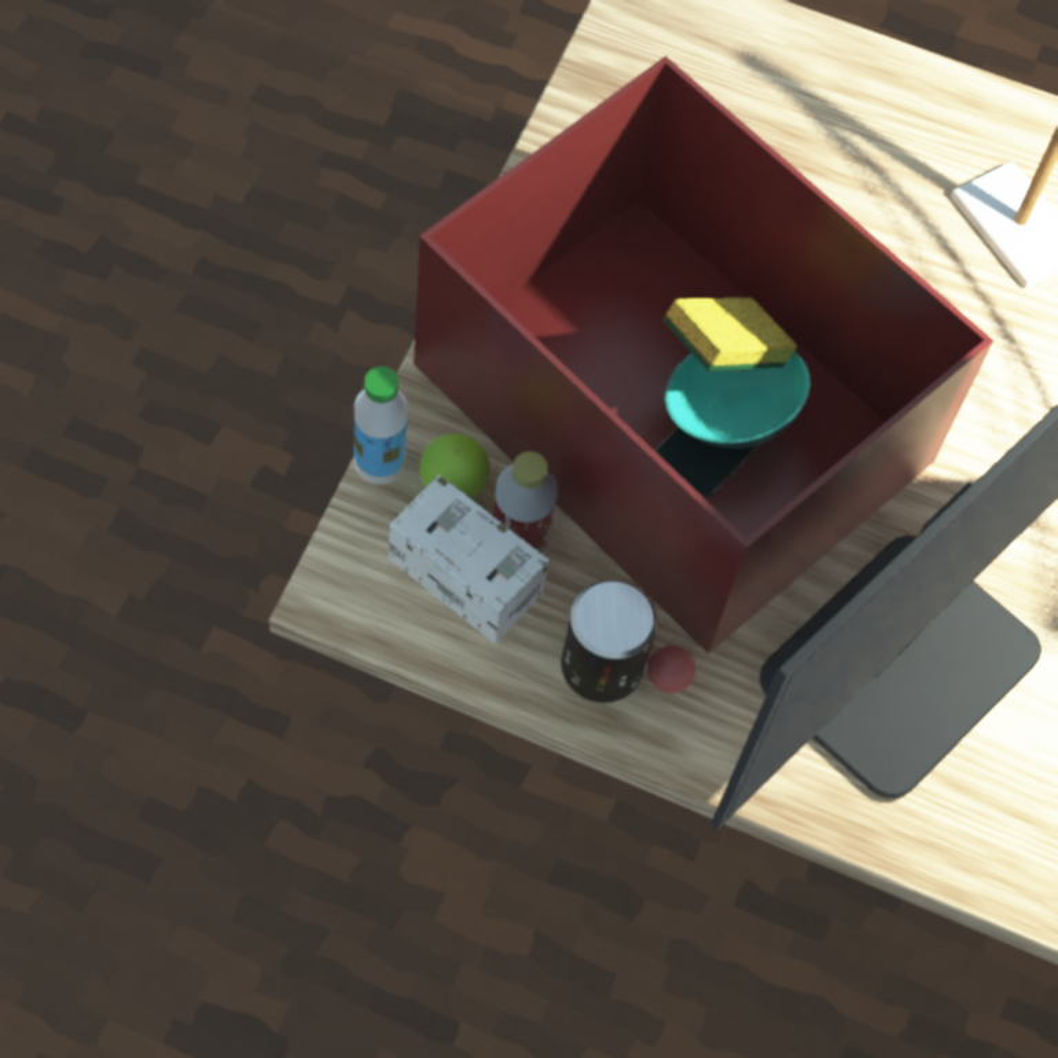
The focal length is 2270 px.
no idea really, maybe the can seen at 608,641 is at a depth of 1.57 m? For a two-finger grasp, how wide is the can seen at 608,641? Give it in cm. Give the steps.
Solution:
Distance from the camera ~ 193.2 cm
Edges: (566, 631), (647, 651)
Apparent size = sqrt((647 - 566)**2 + (651 - 631)**2) = 83 px
Actual size = distance from the camera * apparent size / focal length = 193.2 * 83 / 2270 = 7.1 cm
